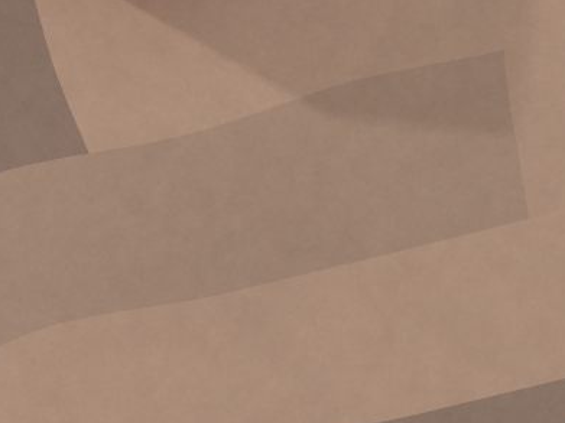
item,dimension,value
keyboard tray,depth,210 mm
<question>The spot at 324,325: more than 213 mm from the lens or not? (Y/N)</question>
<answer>N</answer>
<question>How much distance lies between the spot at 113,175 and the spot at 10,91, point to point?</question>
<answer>23 mm</answer>
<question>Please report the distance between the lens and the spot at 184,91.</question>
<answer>131 mm</answer>
